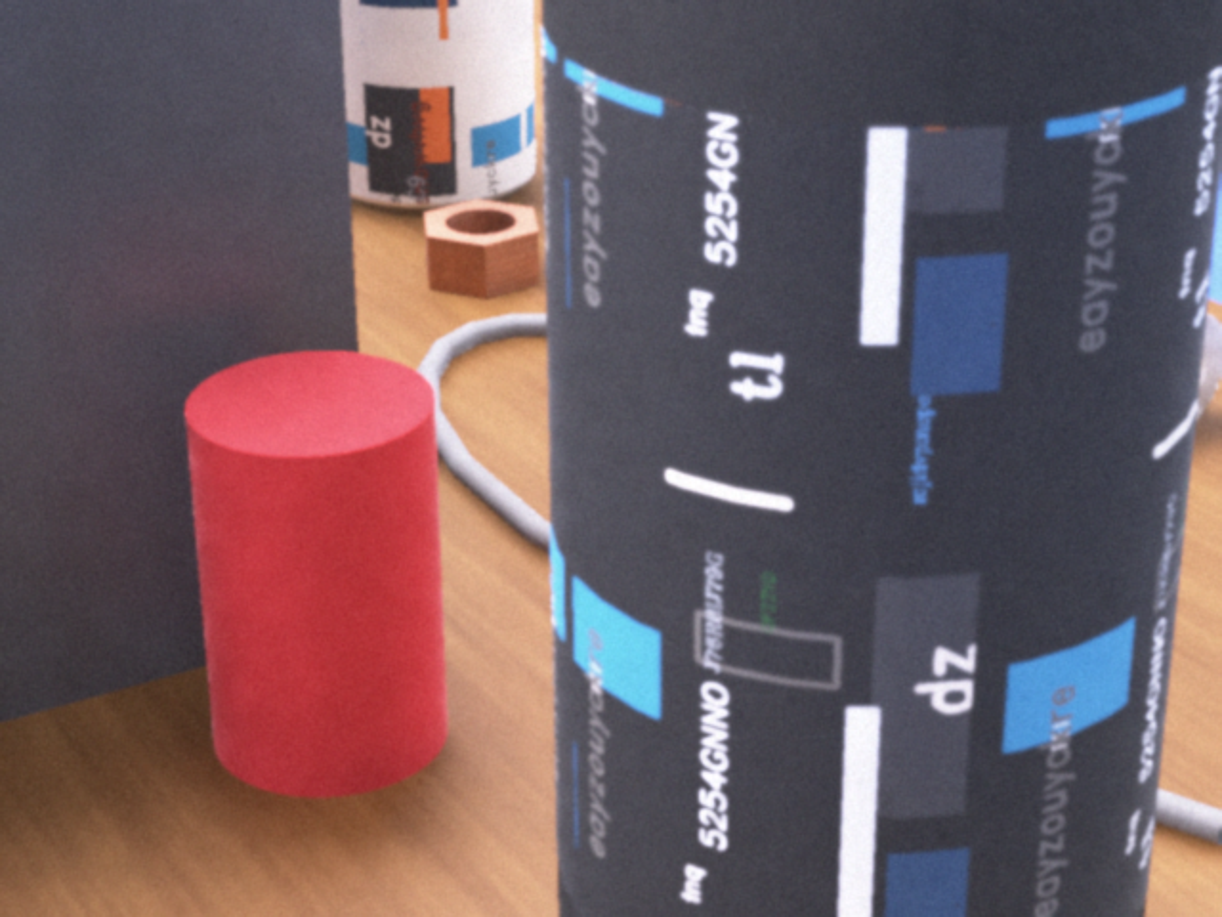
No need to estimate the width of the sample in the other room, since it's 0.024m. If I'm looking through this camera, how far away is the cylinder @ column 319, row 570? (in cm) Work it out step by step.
Real size ≈ 3.8 cm
Endpoints: (201, 580), (439, 568)
Size in the image = √((439 − 201)² + (580 − 568)²) = 238 px
Focal length ≈ 2630 px
Depth = focal length × real size ÷ size in the image = 2630 × 3.8 ÷ 238 = 42.0 cm
